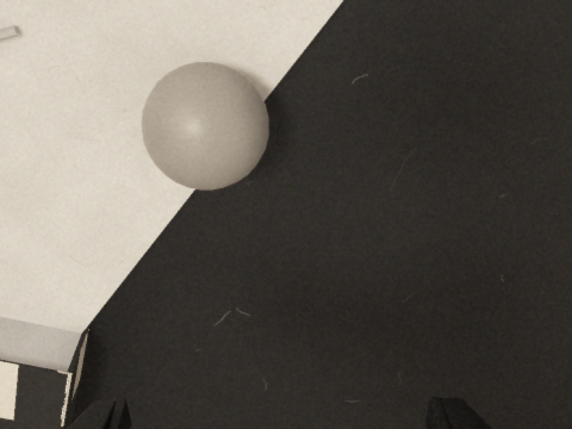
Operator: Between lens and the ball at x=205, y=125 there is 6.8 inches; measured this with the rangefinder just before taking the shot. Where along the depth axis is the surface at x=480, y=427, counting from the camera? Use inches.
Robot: 4.3 inches
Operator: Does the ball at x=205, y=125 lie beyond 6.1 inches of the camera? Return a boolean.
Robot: true
